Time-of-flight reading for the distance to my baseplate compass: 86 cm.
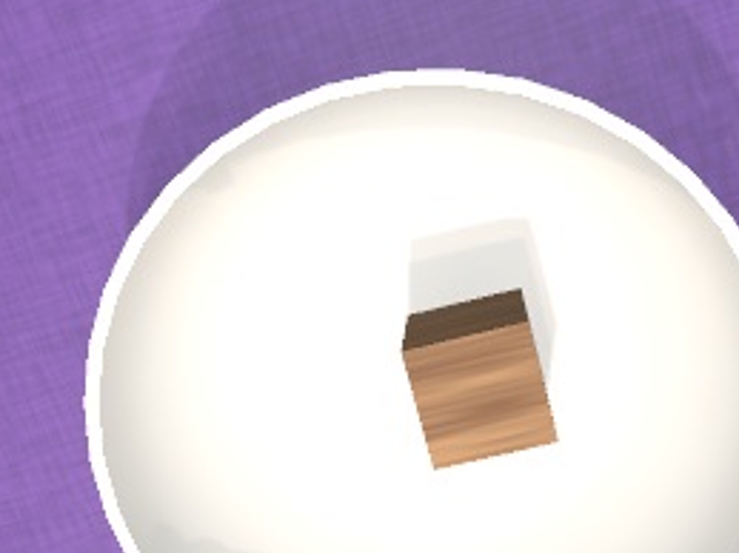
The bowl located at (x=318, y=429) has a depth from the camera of 26 cm.
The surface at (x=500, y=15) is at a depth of 24 cm.
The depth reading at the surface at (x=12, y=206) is 26 cm.
